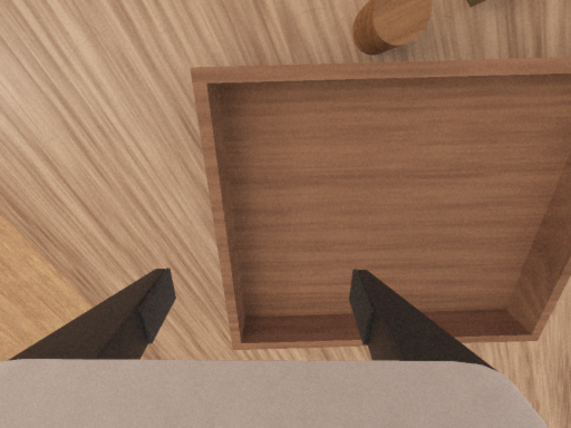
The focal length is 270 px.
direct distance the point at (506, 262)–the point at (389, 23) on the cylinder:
8.4 inches
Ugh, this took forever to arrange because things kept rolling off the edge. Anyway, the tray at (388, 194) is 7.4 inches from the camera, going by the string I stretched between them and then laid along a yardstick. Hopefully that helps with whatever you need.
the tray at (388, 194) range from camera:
7.4 inches
